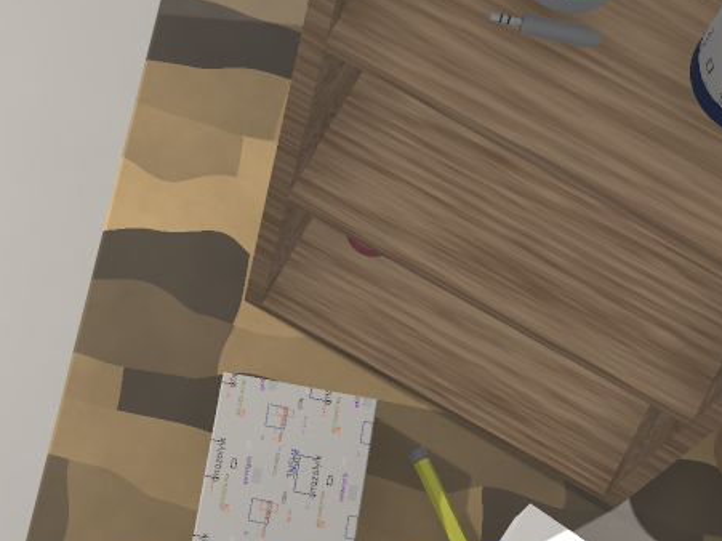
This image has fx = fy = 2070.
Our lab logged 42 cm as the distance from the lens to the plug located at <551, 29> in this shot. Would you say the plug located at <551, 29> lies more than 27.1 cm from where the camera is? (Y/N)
Y
